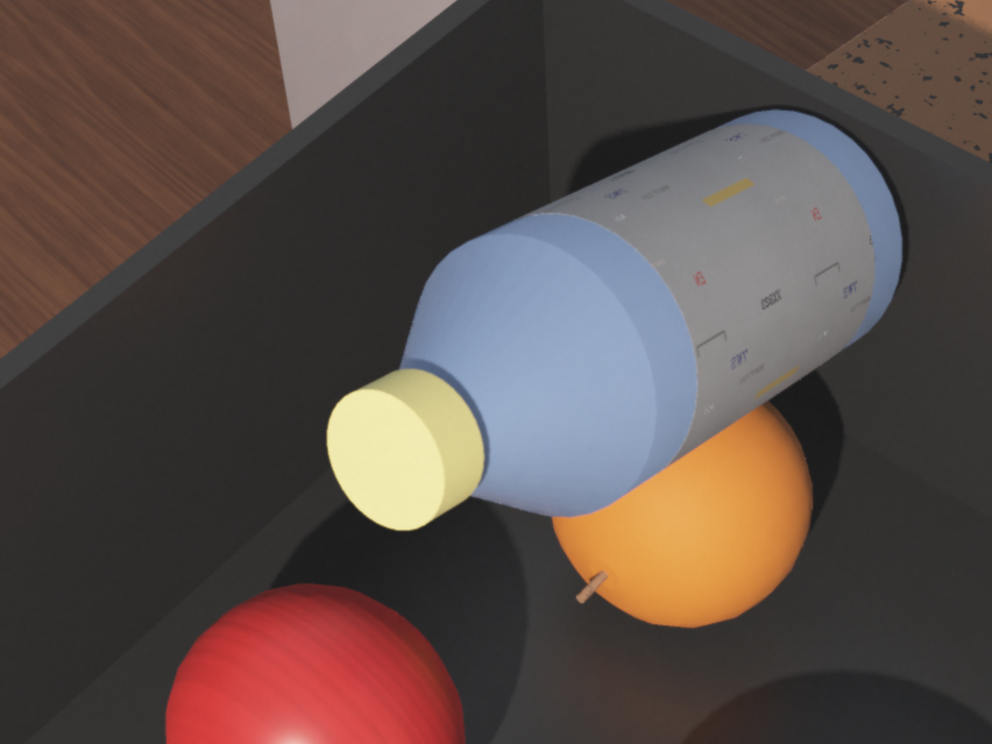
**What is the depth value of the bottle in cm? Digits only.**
42.6

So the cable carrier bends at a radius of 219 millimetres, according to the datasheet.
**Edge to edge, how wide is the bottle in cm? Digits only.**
6.3

